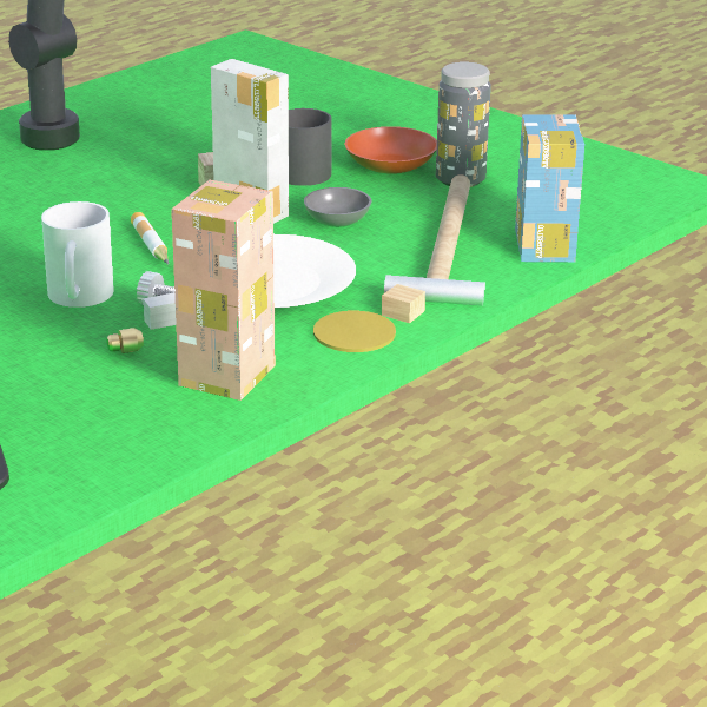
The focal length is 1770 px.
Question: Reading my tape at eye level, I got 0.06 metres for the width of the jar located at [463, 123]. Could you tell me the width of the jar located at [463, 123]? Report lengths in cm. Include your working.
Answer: Physical size ≈ 6.0 cm (from the question)
There's nothing to calculate: the width is 6.0 cm.
